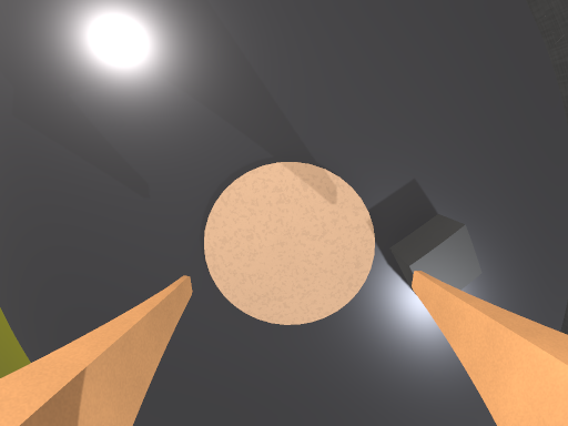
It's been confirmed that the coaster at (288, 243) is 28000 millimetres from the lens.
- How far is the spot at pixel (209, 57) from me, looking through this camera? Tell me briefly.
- 131 millimetres or so.
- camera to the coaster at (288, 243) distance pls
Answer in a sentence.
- 28000 millimetres can't be right. It looks like about 145 millimetres.
